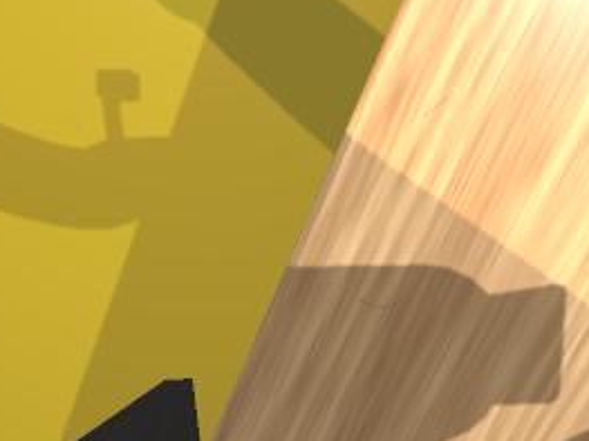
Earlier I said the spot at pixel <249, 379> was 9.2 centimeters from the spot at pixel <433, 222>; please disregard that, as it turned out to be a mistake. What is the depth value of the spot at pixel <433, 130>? 17.1 centimeters
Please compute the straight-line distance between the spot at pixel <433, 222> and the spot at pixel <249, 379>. 6.7 centimeters
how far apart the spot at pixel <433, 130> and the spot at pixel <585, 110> 3.7 centimeters
